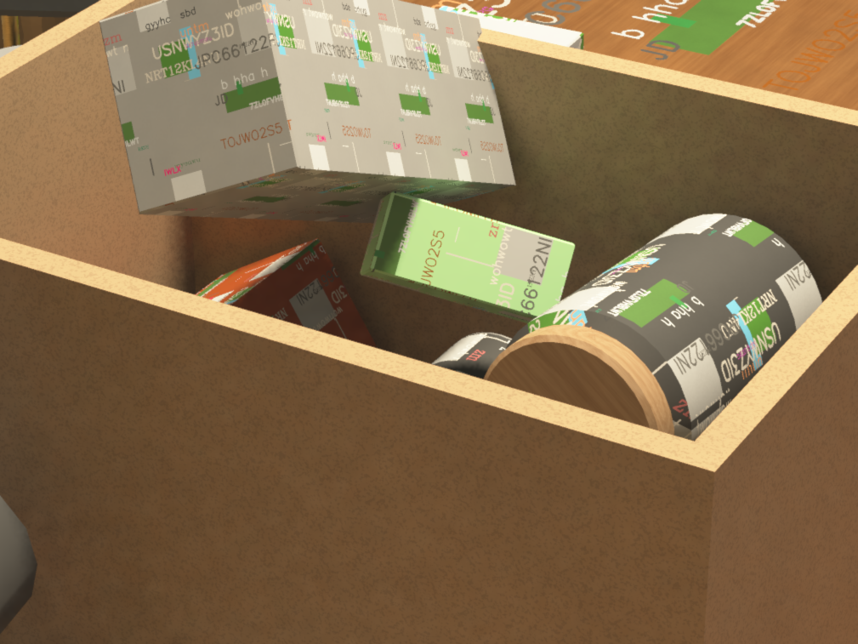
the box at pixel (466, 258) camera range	99.1 centimeters.
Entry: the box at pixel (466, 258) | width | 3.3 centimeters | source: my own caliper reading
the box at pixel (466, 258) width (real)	3.3 centimeters.
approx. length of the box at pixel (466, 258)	7.4 centimeters.
